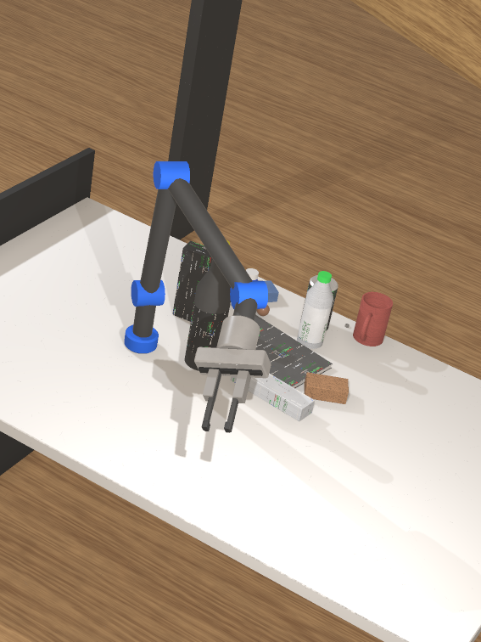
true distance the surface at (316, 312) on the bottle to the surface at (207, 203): 197 cm
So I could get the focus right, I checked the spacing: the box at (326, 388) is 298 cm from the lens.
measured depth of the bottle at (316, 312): 310 cm
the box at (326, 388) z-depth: 298 cm
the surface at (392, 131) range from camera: 599 cm
